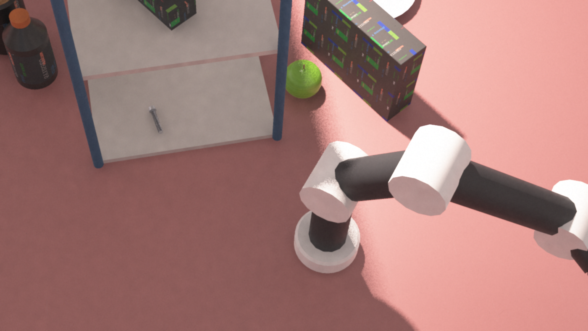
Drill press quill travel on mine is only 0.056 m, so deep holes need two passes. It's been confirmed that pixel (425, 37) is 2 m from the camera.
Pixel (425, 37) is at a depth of 2 m.
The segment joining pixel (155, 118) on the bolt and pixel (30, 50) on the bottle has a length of 0.3 m.
